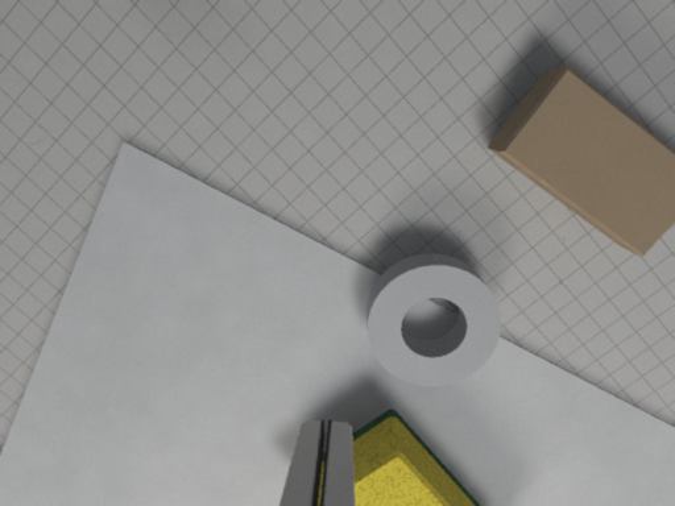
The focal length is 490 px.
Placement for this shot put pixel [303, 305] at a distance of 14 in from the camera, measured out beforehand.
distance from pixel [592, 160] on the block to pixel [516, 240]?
about 2.9 in
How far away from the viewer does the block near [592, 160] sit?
about 11.5 in
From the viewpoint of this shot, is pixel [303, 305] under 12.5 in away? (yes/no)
no
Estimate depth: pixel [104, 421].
about 15.3 in
